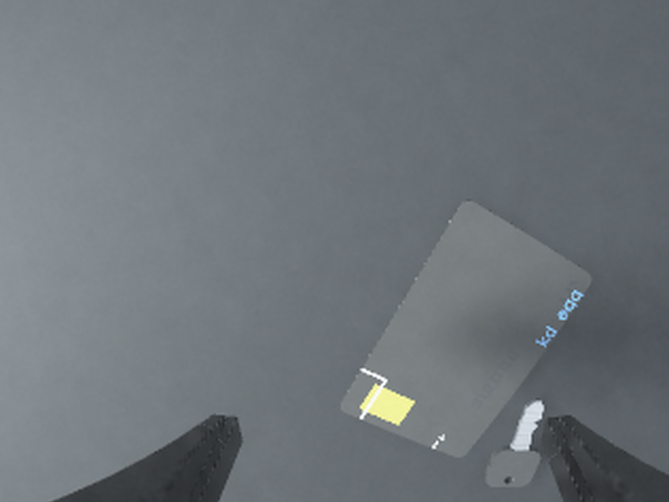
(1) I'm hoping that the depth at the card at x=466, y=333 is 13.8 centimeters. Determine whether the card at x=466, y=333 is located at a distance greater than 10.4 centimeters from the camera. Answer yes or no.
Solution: yes
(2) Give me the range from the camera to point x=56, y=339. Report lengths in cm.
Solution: 16.1
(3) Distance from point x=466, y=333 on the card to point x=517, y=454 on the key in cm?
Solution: 5.9
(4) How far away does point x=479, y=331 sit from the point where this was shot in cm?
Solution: 14.3
